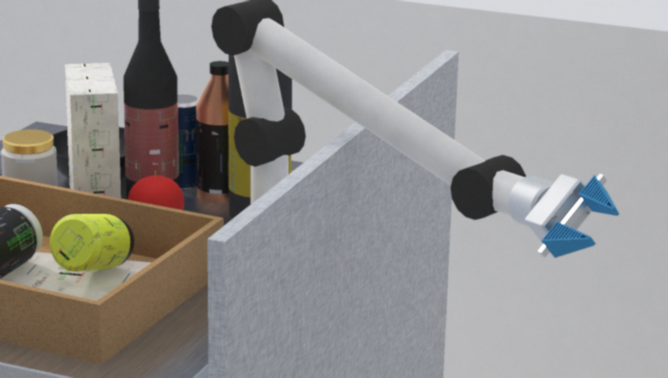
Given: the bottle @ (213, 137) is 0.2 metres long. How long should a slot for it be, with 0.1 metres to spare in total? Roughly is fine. 0.3 metres
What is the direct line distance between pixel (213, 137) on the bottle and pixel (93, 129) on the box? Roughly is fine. 0.2 metres
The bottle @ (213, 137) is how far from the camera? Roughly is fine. 2.3 metres
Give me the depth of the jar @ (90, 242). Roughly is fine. 2 metres
